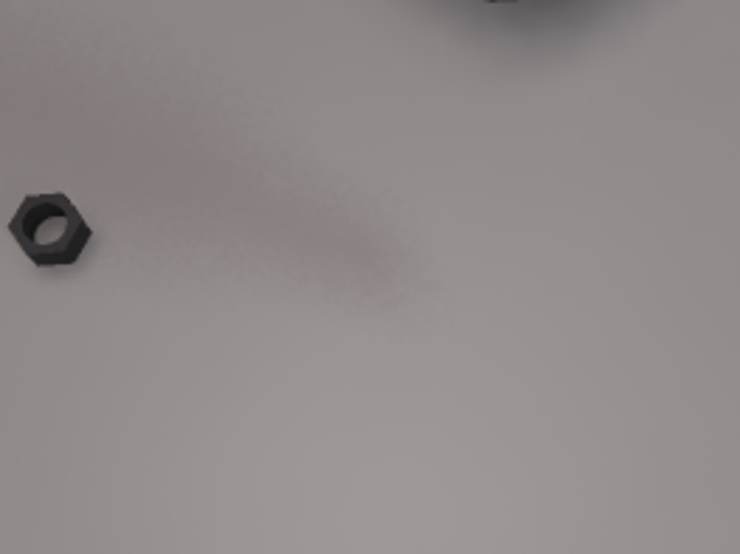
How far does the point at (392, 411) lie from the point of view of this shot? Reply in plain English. I'd say 28.9 centimeters.
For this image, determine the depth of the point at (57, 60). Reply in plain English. About 32.7 centimeters from the camera.
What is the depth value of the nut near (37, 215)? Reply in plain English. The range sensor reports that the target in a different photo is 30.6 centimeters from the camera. The depth is 31.1 centimeters.
